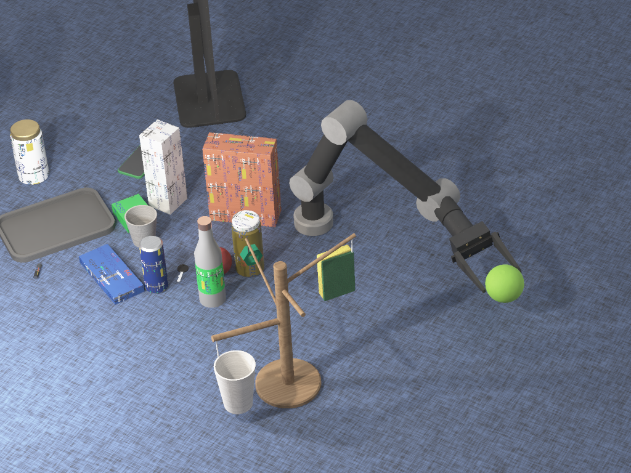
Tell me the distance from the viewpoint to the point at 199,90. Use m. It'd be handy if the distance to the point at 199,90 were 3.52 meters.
4.26 meters.
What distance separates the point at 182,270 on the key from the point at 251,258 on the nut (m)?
0.34 meters.
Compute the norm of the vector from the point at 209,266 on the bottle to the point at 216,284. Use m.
0.06 meters.
